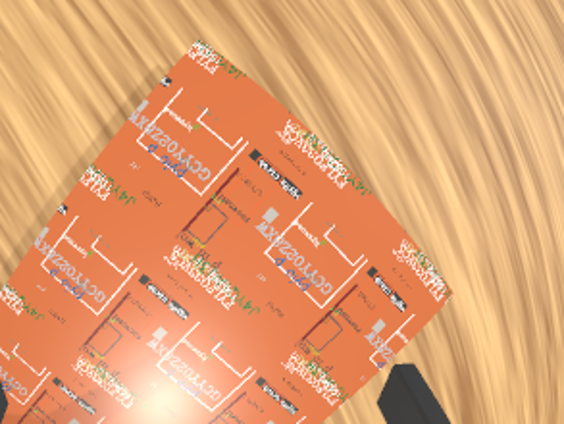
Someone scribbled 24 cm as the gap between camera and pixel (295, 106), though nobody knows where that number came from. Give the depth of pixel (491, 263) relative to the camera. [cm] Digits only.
20
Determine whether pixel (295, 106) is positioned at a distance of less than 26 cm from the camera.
Yes
